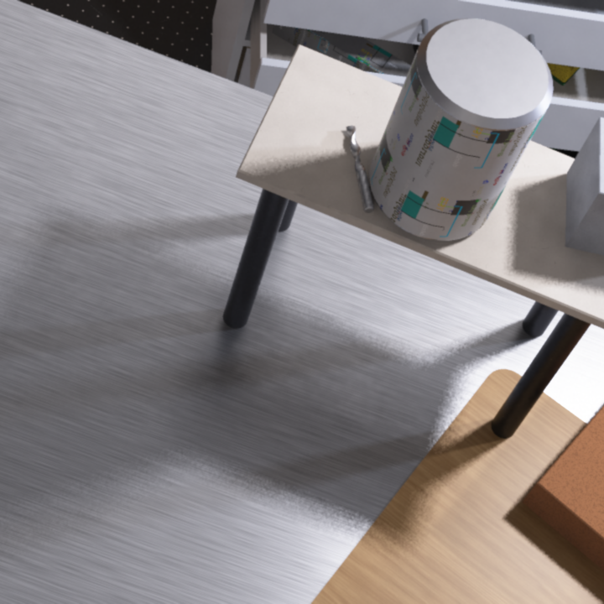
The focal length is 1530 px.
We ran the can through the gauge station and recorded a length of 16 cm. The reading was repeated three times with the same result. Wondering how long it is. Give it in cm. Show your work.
Actual size = 16.0 cm (given)
No estimate is needed, so the answer is 16.0 cm.
